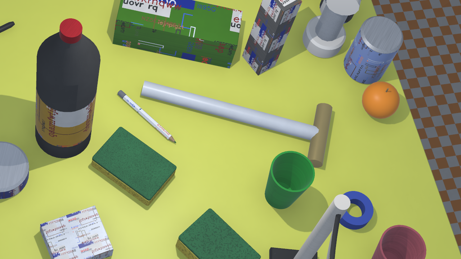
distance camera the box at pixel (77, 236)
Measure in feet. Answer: about 4.9ft
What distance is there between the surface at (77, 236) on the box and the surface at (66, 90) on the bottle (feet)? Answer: about 0.8ft
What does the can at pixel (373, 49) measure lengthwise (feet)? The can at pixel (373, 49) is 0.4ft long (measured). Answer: 0.4ft
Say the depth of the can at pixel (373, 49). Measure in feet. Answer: about 5.4ft
